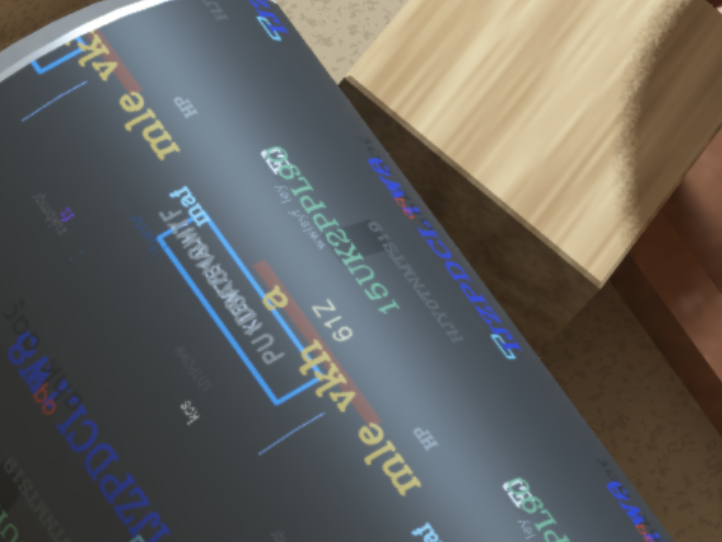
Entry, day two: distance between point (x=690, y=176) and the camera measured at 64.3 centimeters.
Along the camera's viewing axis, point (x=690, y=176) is 64.3 centimeters out.
